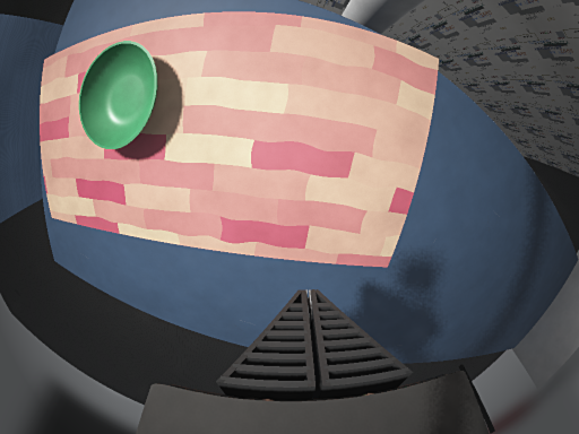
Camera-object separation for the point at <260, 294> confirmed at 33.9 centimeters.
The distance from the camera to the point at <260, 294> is 33.9 centimeters.
